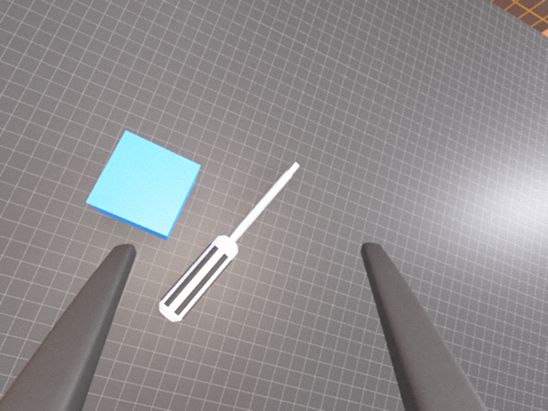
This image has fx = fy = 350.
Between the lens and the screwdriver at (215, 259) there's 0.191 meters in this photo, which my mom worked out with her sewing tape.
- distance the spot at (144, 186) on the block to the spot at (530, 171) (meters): 0.306
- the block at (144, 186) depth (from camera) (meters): 0.164
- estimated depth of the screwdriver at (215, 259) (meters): 0.191
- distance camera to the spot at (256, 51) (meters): 0.235
